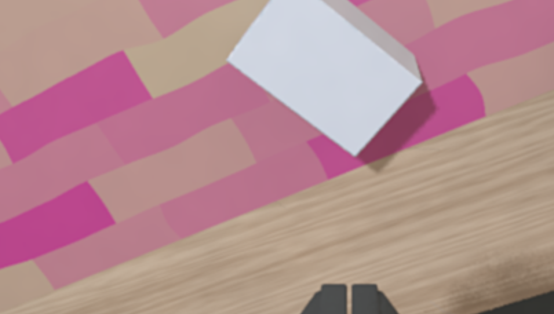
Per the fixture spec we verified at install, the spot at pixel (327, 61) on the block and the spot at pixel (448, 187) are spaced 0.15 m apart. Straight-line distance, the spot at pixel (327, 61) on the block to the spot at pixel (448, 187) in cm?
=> 15 centimetres
